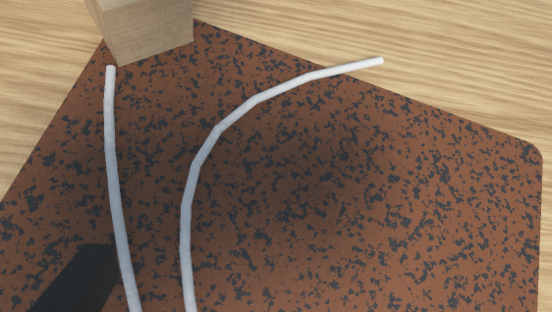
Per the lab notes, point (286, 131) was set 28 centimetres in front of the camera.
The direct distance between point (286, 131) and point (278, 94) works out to 3 centimetres.
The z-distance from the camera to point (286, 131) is 28 centimetres.
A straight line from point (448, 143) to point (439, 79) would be 5 centimetres long.
